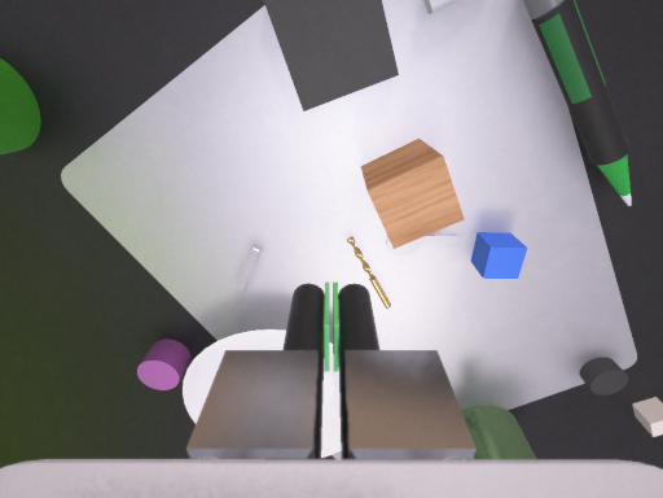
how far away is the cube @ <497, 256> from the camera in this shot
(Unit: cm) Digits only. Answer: 21.9
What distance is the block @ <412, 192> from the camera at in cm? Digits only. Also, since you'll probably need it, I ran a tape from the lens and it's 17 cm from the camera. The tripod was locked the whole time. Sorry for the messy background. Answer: 17
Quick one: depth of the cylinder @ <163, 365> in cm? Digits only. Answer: 26.8
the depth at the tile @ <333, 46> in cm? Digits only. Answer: 17.9
